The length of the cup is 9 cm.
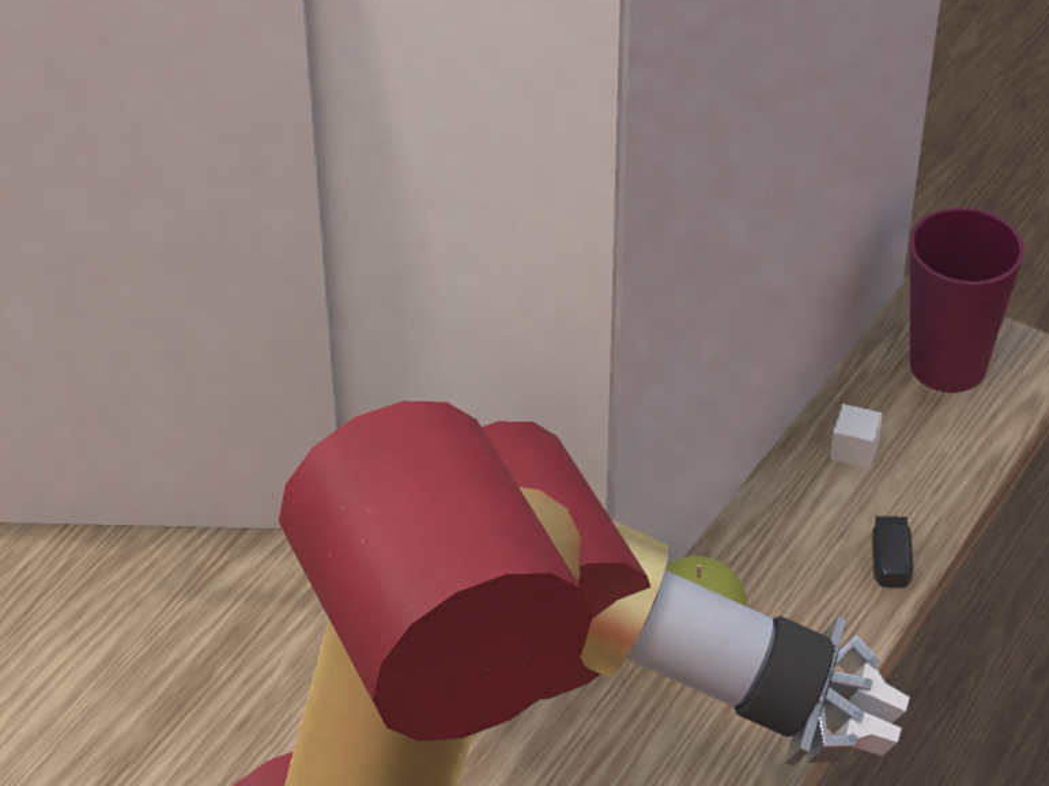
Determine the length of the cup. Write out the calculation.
Real size = 9.0 cm (your figure)
So the length is 9.0 cm.
